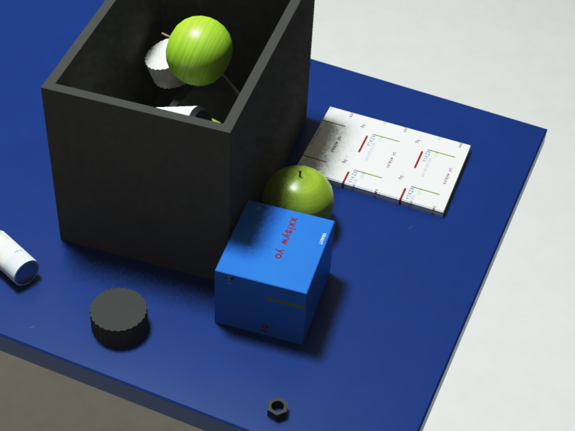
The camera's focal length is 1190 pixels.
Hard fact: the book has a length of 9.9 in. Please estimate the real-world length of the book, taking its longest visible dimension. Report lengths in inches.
9.9
